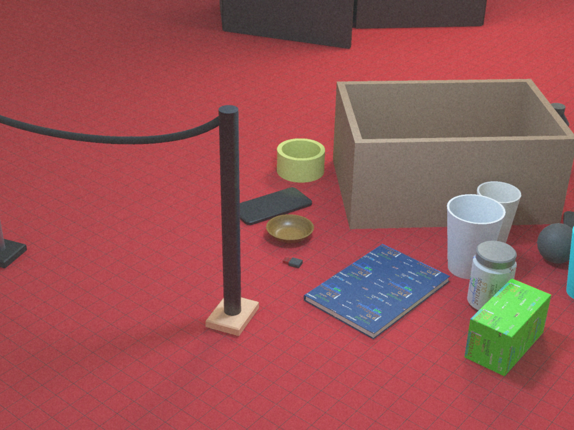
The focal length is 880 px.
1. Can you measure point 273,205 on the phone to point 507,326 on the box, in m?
0.5 meters.
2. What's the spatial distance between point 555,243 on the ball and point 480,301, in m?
0.2 meters.
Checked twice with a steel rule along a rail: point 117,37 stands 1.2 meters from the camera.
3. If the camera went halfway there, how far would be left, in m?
0.6 meters.
